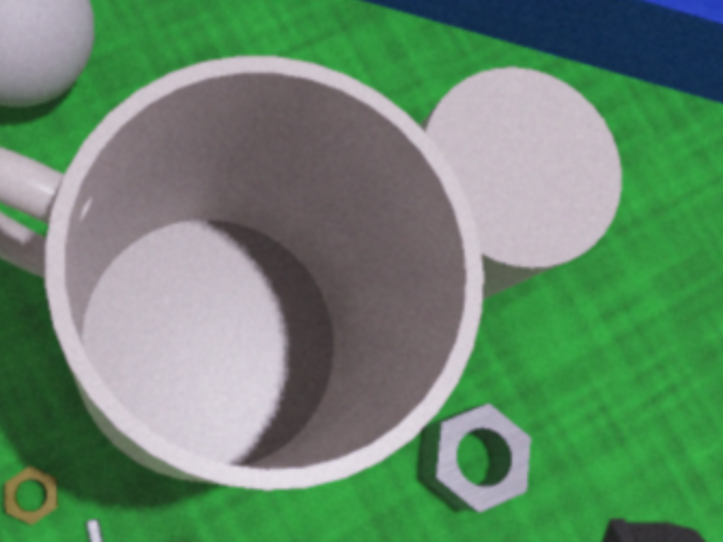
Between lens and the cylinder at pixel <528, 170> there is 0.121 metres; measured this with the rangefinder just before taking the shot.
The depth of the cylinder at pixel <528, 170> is 0.121 metres.
